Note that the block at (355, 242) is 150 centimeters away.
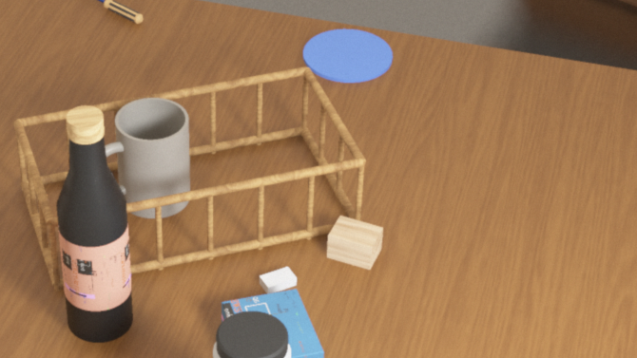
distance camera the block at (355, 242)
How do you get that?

Depth = 150.0 cm, as given
Answer: 150.0 cm
